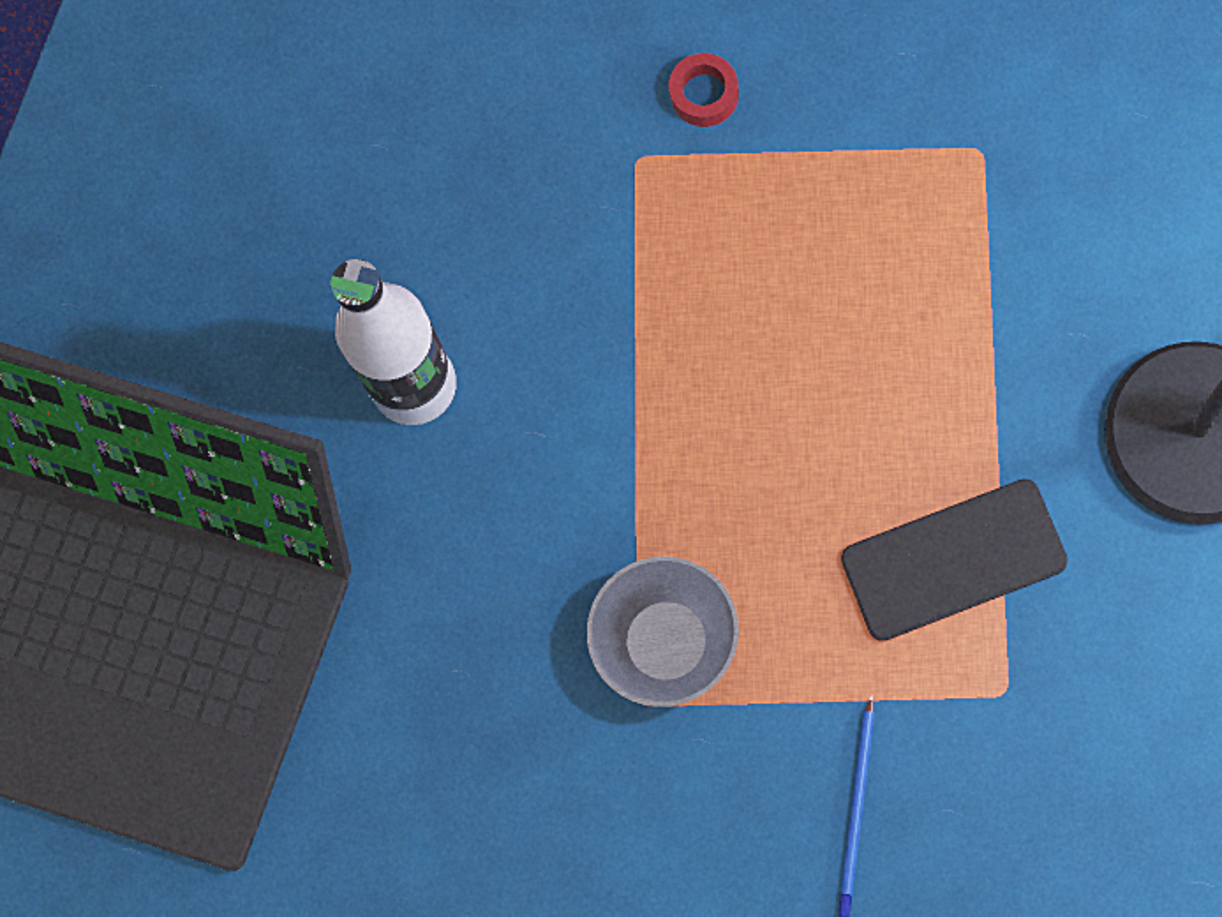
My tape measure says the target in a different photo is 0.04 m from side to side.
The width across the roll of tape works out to 0.05 m.
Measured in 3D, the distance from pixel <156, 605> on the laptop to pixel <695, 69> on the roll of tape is 0.54 m.
